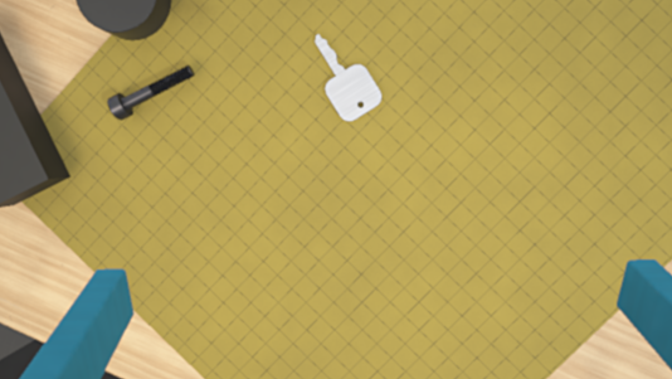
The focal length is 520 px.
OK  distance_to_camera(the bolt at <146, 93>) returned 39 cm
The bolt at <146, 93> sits 39 cm from the camera.
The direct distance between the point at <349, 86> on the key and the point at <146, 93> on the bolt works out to 15.3 cm.
